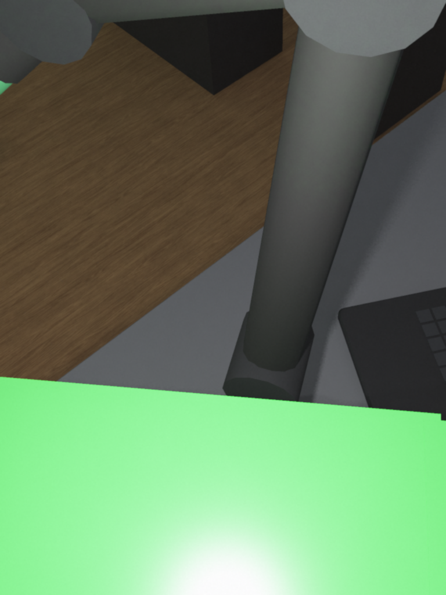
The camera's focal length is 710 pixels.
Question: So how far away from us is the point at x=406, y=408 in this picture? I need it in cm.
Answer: 75.5cm.

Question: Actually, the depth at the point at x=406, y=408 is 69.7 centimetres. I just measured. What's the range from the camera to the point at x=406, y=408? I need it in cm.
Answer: 69.7cm.

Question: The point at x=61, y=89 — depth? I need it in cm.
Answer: 220.2cm.

